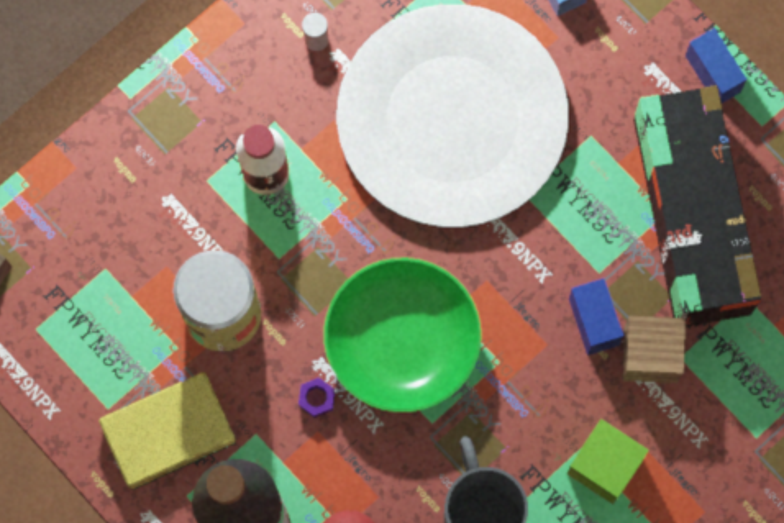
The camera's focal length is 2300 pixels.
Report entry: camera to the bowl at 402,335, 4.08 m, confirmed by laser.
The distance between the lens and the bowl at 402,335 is 4.08 m.
